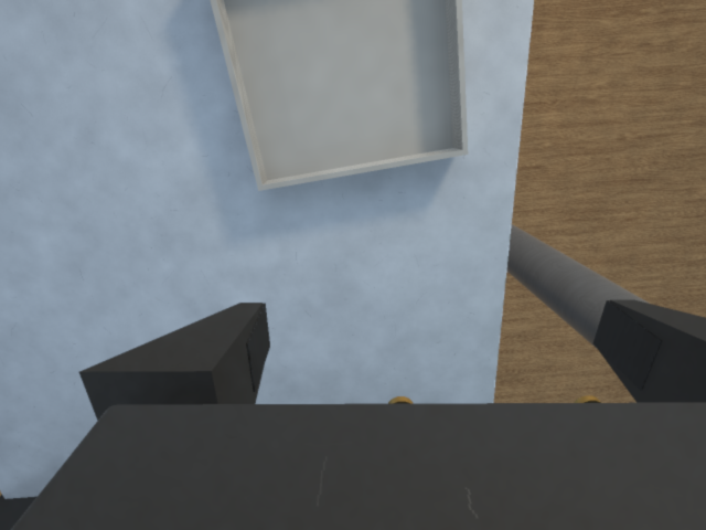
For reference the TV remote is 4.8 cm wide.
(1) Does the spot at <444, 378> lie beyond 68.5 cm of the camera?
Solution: Nope
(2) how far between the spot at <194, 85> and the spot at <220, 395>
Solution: About 35.8 cm
